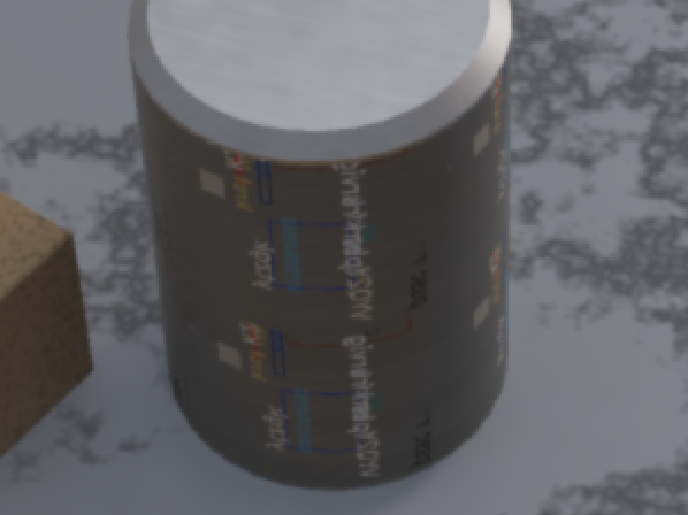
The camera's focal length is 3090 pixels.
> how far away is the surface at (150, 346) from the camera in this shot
0.683 m
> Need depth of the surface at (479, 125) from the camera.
0.588 m
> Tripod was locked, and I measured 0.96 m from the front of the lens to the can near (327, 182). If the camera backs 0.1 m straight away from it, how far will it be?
1.06 m
